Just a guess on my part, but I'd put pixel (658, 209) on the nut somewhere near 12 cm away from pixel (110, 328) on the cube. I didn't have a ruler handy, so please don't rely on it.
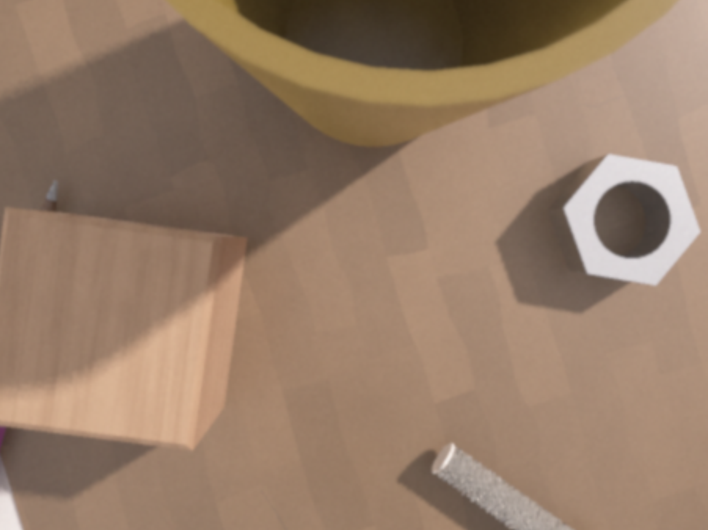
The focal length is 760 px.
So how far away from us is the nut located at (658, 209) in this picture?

The nut located at (658, 209) sits about 16.7 cm away.

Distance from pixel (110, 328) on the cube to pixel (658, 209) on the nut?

Close to 11.7 cm.

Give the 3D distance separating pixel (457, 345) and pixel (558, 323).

It's about 2.4 cm.

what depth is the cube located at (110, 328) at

It's roughly 13.5 cm from the lens.

